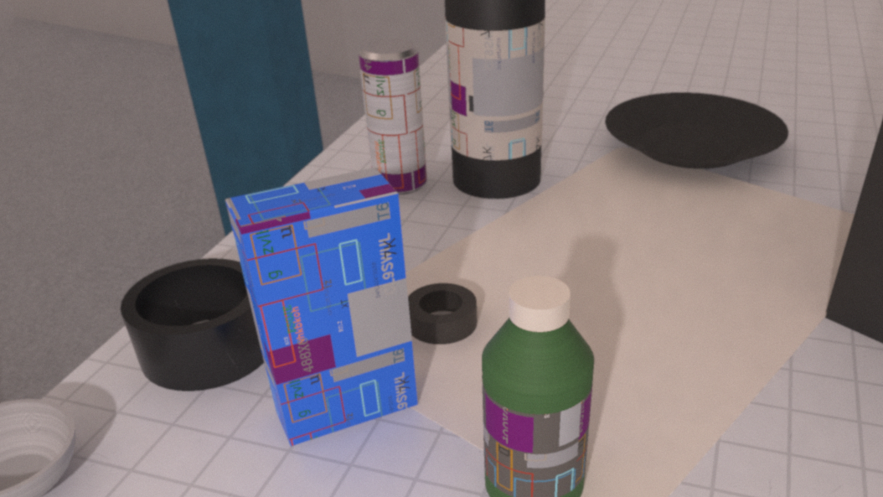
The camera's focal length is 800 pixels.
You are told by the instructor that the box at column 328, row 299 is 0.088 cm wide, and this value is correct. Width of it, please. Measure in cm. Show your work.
0.088 cm can't be right, so I'll go by the picture.
Depth ≈ 45.4 cm
Opposite edges: (254, 323), (406, 287)
Span in pixels = √((406 - 254)² + (323 - 287)²) = 156 px
Physical span = depth · span in pixels / focal length = 45.4 · 156 / 800 = 8.9 cm
